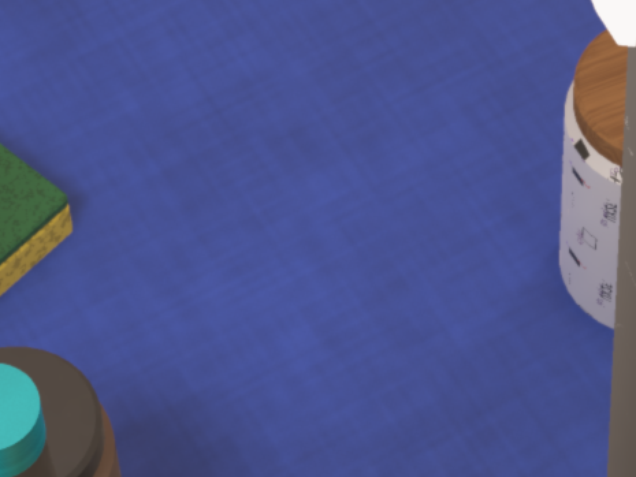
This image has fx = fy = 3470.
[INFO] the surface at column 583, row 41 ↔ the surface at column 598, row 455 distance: 0.2 meters
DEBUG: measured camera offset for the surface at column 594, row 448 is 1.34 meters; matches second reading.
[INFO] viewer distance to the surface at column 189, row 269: 1.39 meters
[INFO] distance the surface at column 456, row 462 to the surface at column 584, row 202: 0.11 meters
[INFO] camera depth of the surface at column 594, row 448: 1.34 meters
